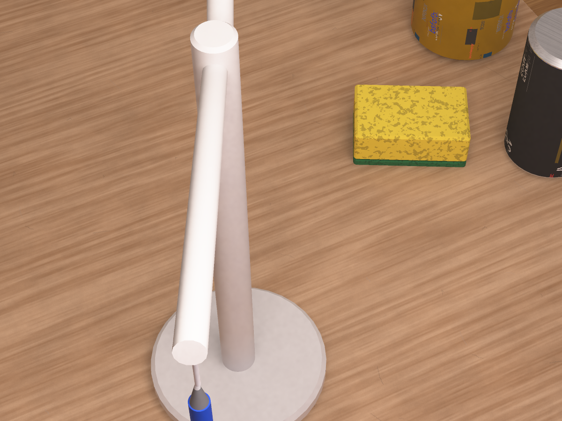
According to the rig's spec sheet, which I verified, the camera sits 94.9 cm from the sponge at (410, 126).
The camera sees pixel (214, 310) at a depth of 86.1 cm.
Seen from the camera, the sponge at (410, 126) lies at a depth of 94.9 cm.
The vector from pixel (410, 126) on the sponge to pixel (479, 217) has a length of 9.8 cm.
